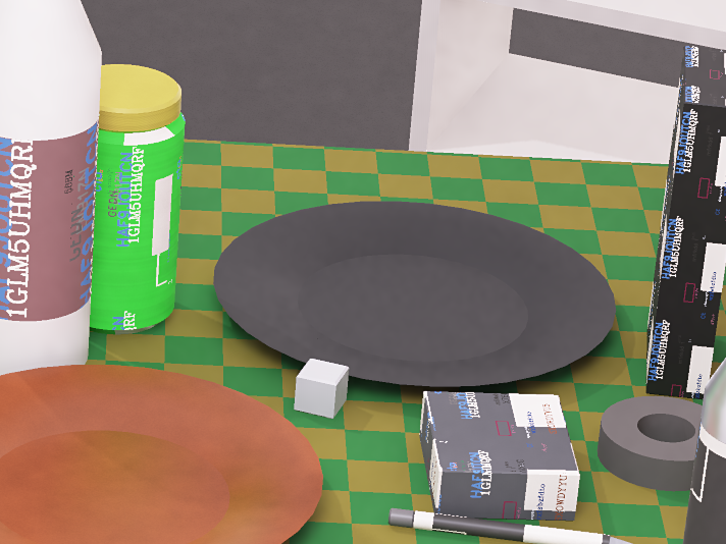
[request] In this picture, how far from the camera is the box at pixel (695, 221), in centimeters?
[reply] 191cm
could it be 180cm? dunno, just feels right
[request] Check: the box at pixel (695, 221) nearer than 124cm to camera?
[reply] no
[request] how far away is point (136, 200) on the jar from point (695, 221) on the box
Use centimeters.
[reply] 31cm
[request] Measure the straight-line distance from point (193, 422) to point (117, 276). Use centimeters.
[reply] 12cm
